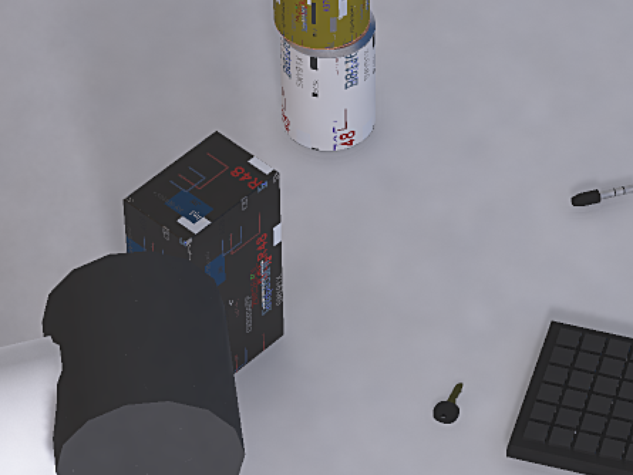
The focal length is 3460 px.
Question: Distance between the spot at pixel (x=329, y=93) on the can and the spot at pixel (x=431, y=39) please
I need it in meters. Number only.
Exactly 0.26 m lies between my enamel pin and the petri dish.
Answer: 0.17

